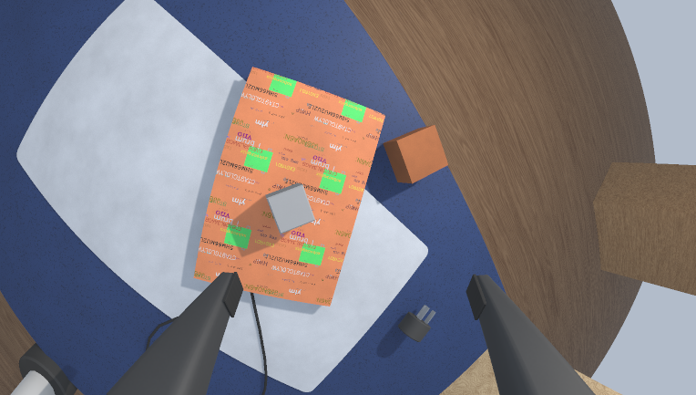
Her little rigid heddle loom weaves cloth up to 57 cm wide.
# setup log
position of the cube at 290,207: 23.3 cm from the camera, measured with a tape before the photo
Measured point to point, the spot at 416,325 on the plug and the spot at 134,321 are 32.7 cm apart.
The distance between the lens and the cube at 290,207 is 23.3 cm.
